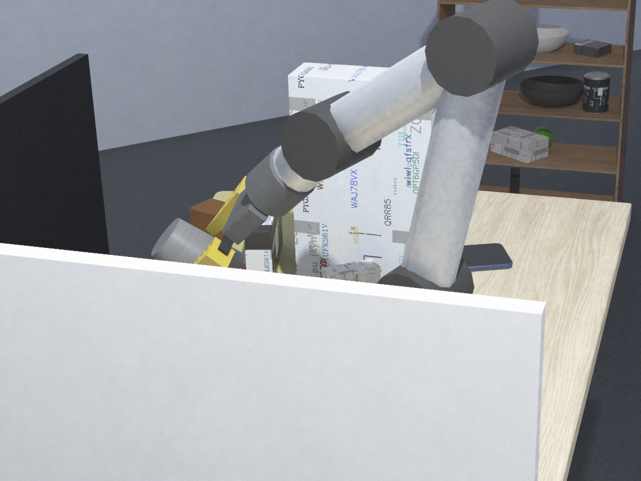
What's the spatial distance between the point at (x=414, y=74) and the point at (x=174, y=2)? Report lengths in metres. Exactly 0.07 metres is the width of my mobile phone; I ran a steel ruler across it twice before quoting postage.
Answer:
3.373
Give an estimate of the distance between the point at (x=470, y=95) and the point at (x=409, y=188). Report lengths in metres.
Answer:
0.406
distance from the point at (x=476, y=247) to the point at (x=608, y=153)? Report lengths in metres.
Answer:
2.157
